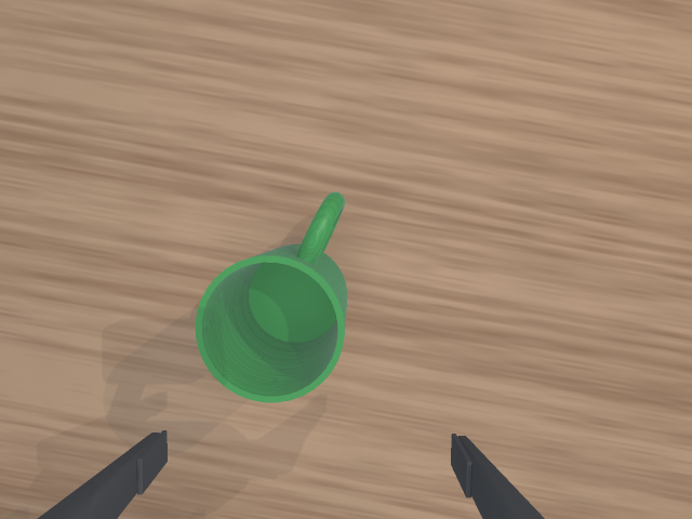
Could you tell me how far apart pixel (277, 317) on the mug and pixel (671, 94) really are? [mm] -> 285 mm
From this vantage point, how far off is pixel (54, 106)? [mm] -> 279 mm
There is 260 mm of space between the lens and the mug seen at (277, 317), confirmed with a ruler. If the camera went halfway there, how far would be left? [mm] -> 130 mm
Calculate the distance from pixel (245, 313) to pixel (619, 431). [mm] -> 236 mm
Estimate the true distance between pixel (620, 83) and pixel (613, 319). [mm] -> 136 mm
